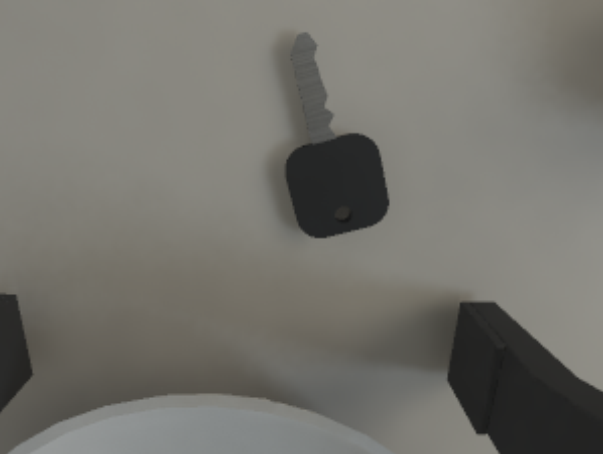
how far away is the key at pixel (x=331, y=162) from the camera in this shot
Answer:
96 mm
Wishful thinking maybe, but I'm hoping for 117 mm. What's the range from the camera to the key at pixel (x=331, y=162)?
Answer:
96 mm
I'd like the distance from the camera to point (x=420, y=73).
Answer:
95 mm
